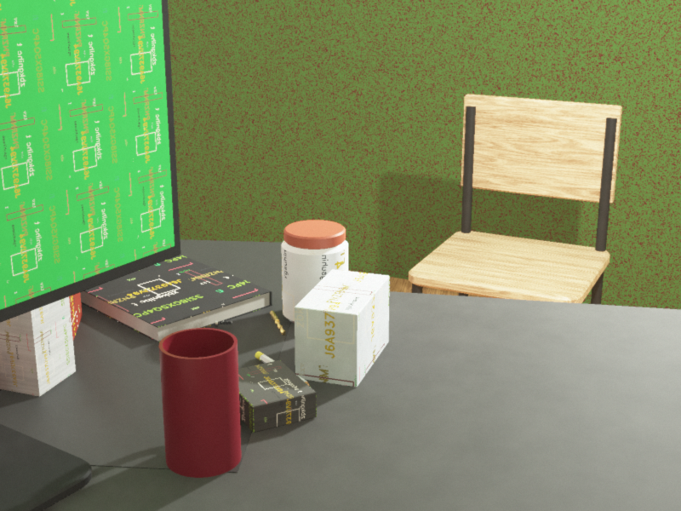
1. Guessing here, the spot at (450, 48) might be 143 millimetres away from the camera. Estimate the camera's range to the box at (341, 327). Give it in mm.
1041 millimetres
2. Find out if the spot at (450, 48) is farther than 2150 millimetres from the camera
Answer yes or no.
Yes
